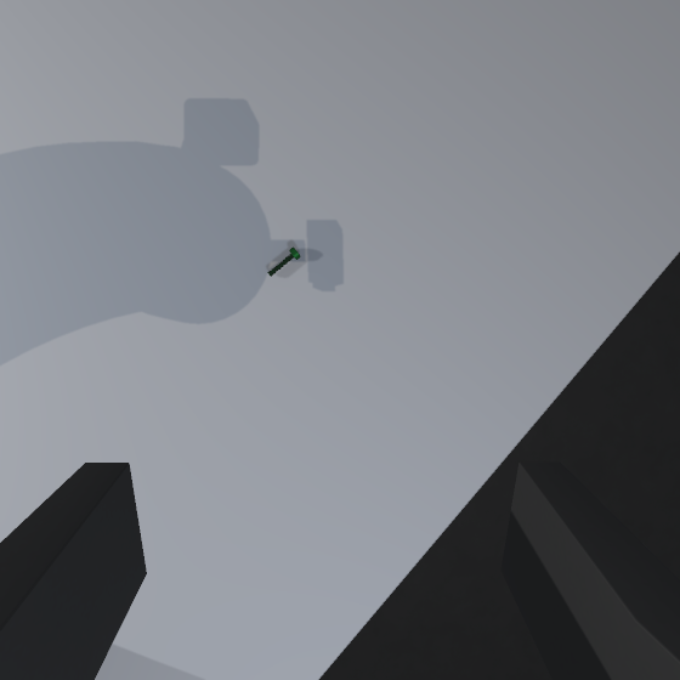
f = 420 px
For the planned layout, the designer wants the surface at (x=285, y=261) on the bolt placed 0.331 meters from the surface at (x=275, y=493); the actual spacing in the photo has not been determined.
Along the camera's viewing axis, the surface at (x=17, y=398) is 0.256 meters out.
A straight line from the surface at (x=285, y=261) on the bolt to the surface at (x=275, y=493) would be 0.15 meters long.
